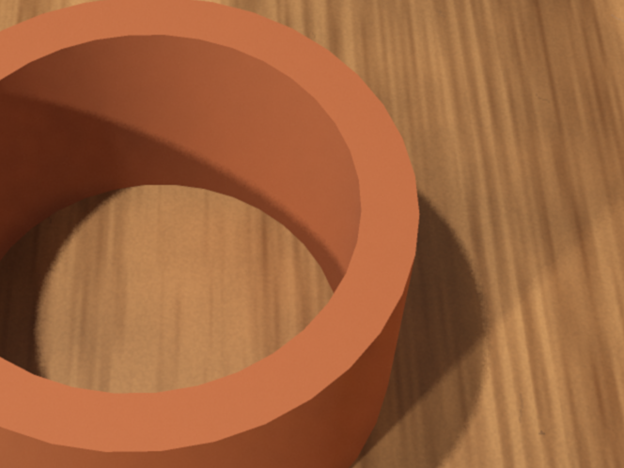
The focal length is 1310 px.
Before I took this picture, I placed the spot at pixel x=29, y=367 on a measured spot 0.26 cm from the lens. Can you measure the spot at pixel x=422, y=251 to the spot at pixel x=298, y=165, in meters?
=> 0.037 metres.
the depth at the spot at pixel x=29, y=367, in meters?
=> I think there's been a mix-up: it looks like 0.26 metres, not 0.26 cm.
